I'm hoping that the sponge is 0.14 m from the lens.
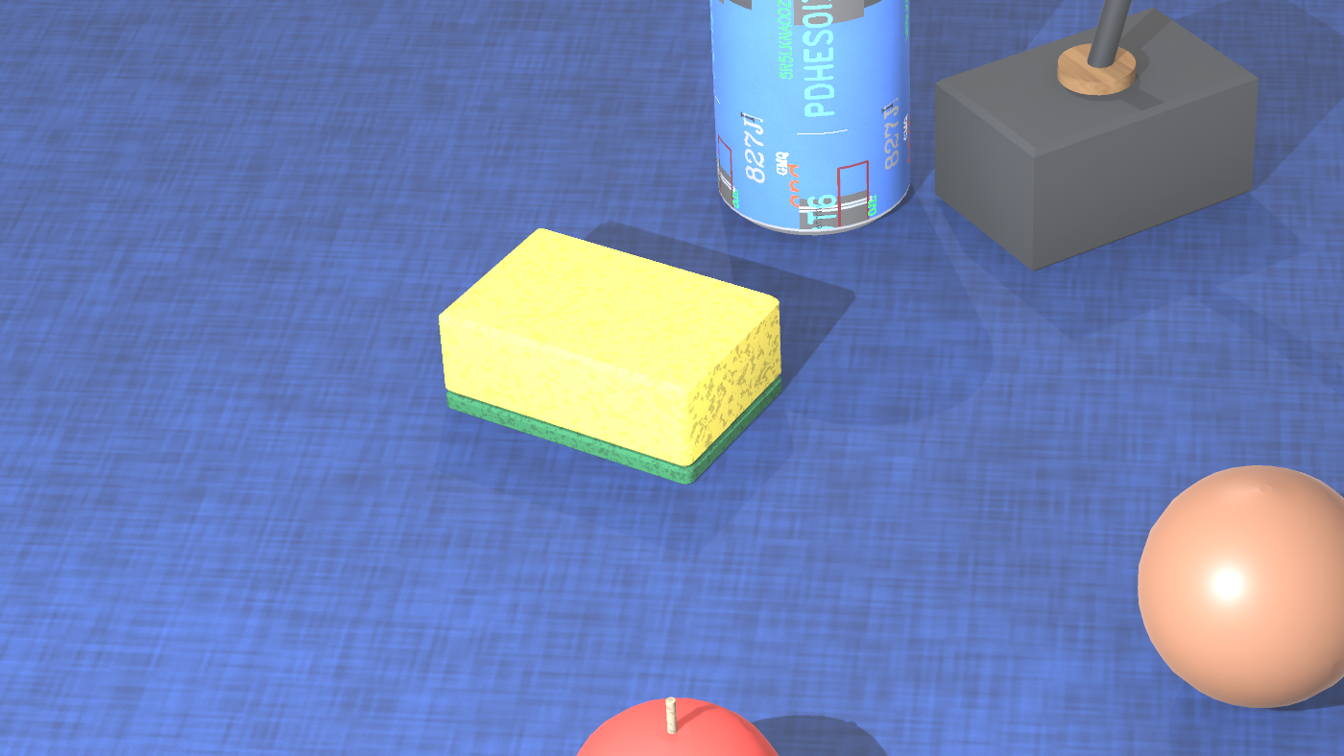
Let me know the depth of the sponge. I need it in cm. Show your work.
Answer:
Actual size ~ 10.5 cm
Edges: (448, 307), (770, 402)
Size in pixels = sqrt((770 - 448)**2 + (402 - 307)**2) = 336 px
Focal length ~ 3510 px
Distance from the camera = focal length * actual size / size in pixels = 3510 * 10.5 / 336 = 109.7 cm
